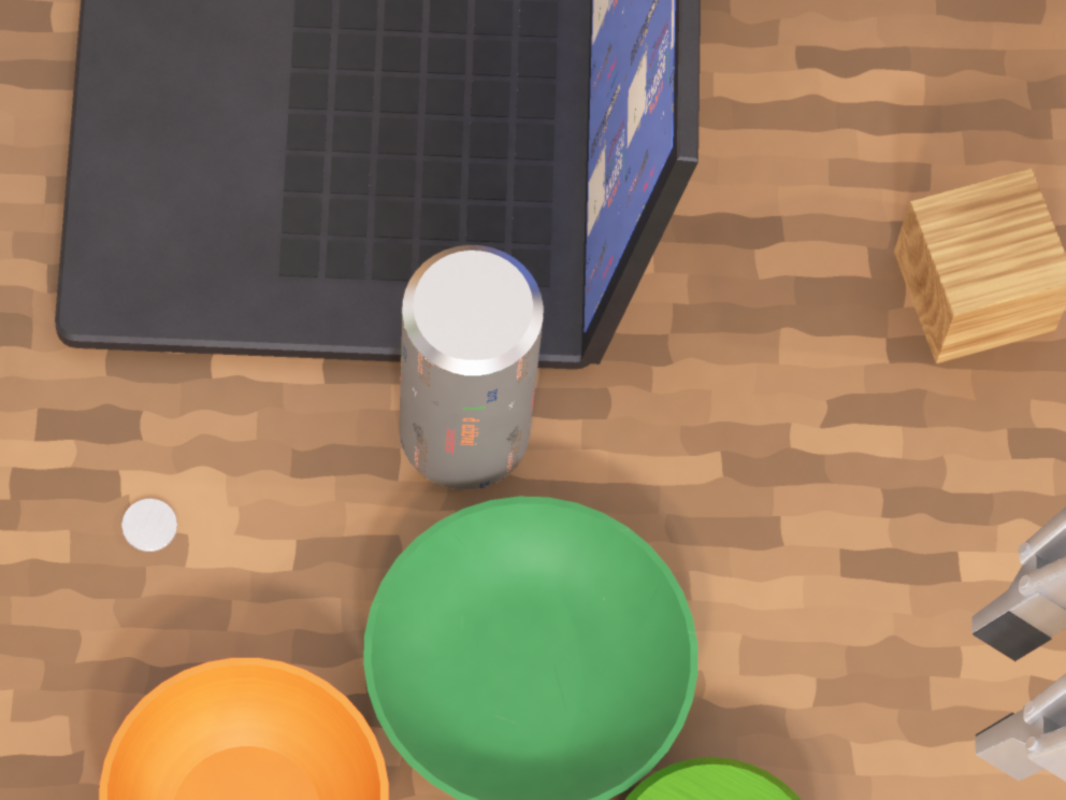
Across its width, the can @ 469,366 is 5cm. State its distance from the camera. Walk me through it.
Real size = 5.0 cm (given)
Endpoints: (400, 365), (537, 369)
Size in pixels = √((537 - 400)² + (369 - 365)²) = 137 px
Focal length ≈ 3940 px
Distance = focal length × real size / size in pixels = 3940 × 5.0 / 137 = 143.8 cm
